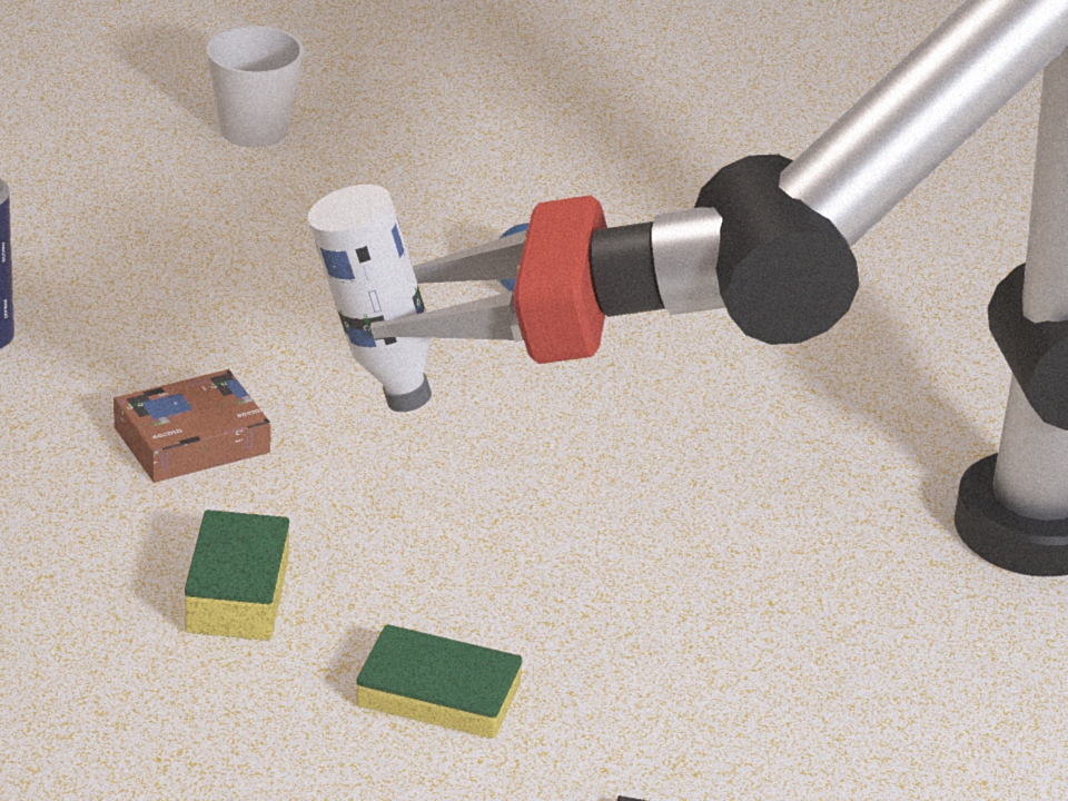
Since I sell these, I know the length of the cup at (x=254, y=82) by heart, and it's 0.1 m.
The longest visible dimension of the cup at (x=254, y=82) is 0.1 m.
